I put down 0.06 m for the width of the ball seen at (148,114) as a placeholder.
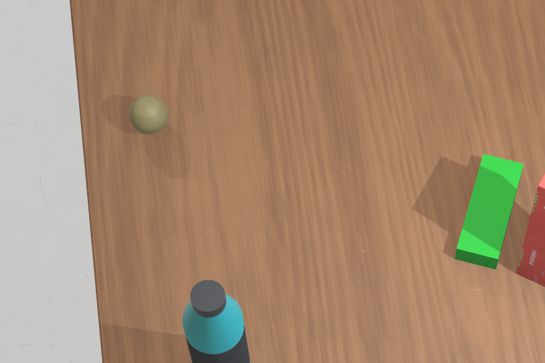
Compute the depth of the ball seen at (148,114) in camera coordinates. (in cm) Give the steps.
True size ≈ 3.9 cm
Edges: (129, 114), (167, 114)
Size in pixels = 167 − 129 = 38 px
Focal length ≈ 1440 px
Depth = focal length × true size ÷ size in pixels = 1440 × 3.9 ÷ 38 = 147.8 cm
